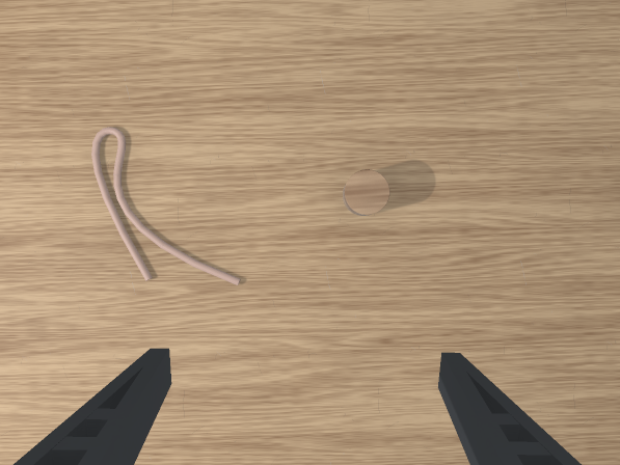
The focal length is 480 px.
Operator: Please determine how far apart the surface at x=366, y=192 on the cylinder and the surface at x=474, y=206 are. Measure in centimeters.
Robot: 10.9
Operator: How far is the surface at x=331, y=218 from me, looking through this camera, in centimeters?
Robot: 43.2
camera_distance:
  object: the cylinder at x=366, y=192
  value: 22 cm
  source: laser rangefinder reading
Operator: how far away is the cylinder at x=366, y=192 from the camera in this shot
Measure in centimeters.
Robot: 22
